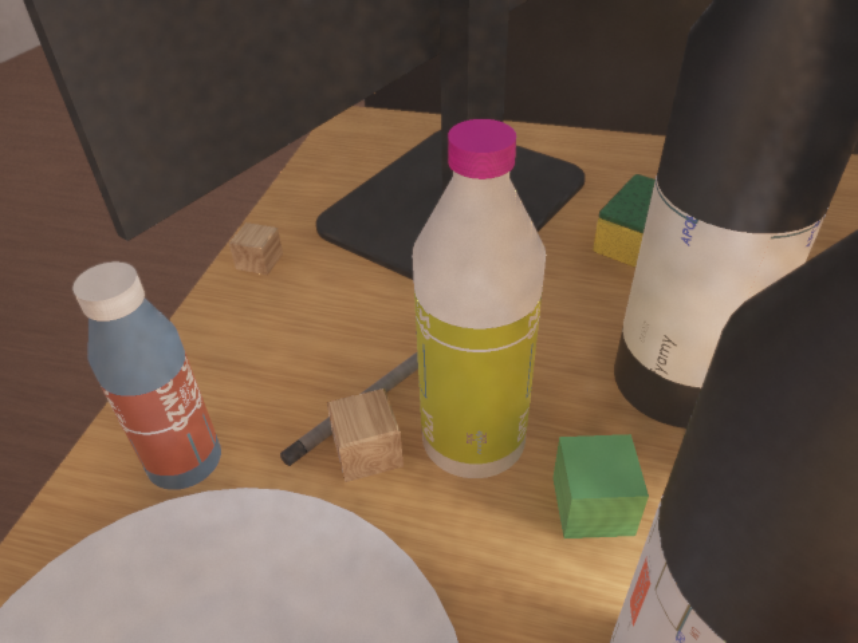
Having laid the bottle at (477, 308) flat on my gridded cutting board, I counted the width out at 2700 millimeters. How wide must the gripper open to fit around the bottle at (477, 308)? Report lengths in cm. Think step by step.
2700 millimeters can't be right, so I'll go by the picture.
Depth: about 35.5 cm
Endpoints: (414, 298), (540, 298)
Apparent span = 540 - 414 = 126 px
Focal length: about 710 px
Real span = depth * apparent span / focal length = 35.5 * 126 / 710 = 6.3 cm
